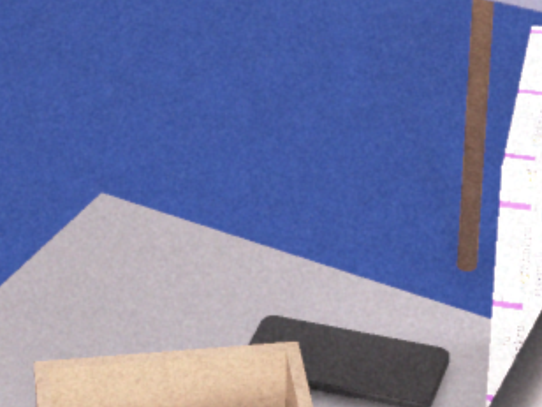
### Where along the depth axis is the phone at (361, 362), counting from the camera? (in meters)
1.97

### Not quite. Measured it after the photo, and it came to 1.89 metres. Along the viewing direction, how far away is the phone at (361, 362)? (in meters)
1.89

